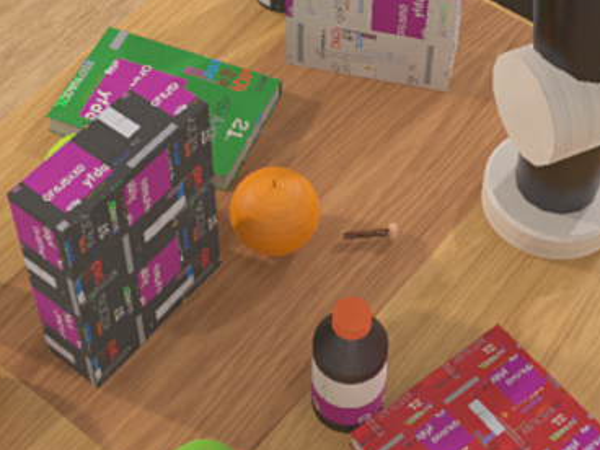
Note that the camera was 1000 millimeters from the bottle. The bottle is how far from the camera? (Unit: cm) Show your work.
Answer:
Distance from the camera = 100.0 cm (from the question)
There's nothing to calculate: the depth is 100.0 cm.
